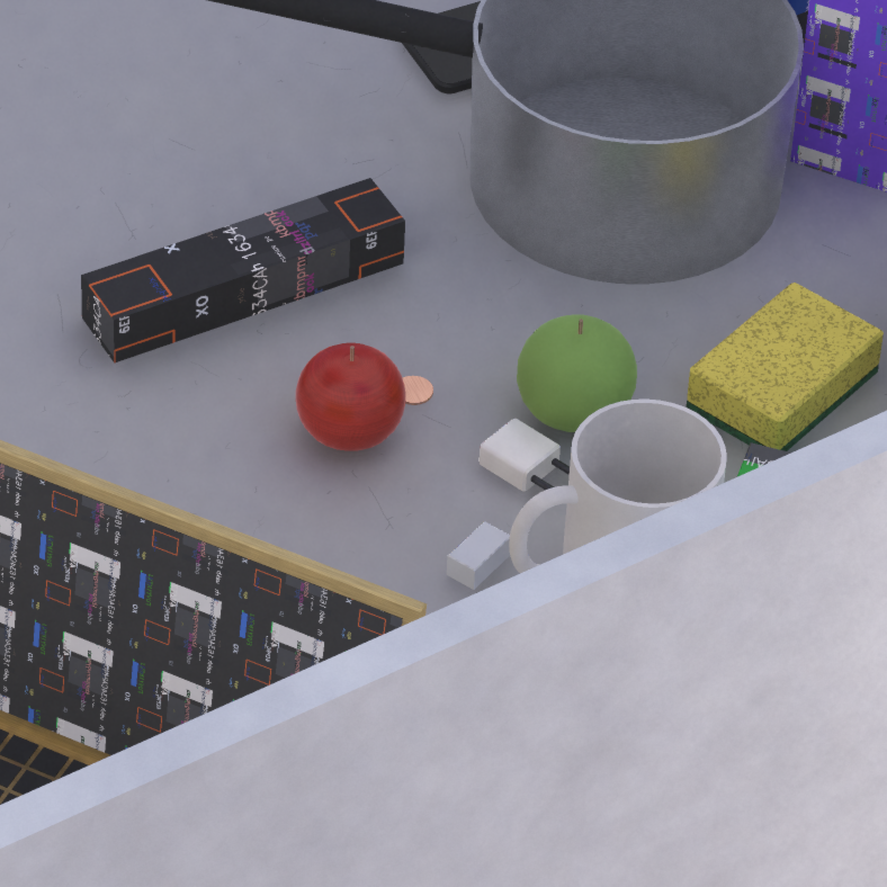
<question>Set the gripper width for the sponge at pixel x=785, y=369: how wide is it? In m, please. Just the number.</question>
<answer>0.07</answer>
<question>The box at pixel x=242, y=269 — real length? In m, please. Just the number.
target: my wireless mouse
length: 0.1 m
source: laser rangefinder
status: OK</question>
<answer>0.2</answer>
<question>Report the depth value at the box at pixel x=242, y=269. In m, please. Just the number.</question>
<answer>2.79</answer>
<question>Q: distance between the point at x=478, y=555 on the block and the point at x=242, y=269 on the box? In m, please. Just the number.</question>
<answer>0.26</answer>
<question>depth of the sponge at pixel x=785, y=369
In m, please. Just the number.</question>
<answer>2.73</answer>
